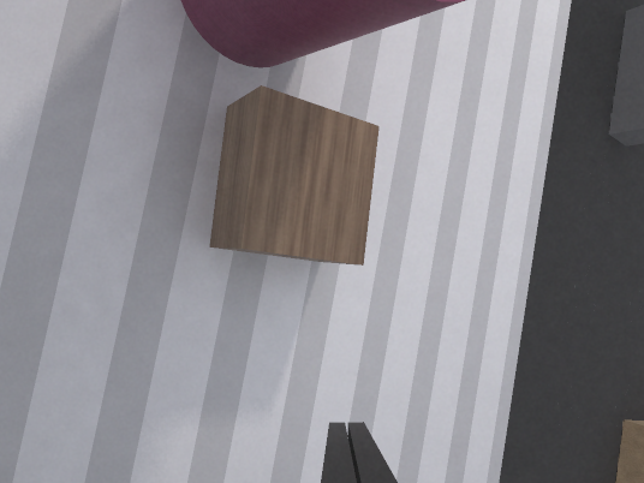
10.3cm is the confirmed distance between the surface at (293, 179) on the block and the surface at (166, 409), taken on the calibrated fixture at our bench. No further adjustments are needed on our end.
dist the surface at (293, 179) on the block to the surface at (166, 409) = 10.3cm
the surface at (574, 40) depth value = 151.4cm
